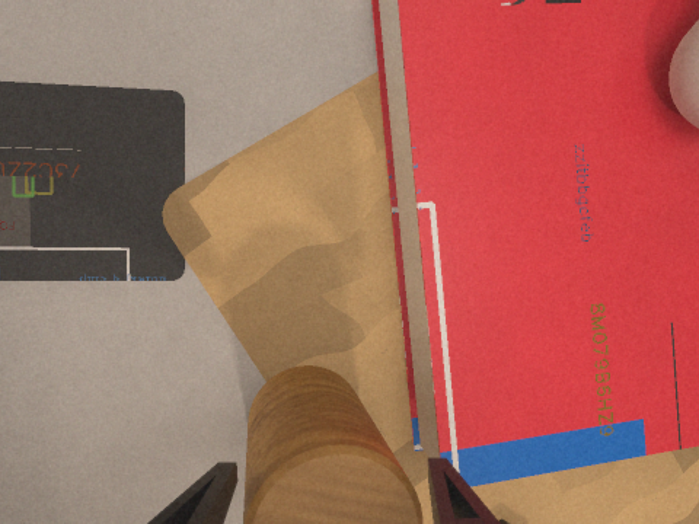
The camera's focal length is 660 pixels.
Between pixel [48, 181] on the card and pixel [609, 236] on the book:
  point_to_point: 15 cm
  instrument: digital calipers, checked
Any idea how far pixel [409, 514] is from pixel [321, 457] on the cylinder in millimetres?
20 mm
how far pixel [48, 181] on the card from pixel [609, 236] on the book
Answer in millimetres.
150 mm
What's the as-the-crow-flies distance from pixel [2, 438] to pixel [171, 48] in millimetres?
116 mm
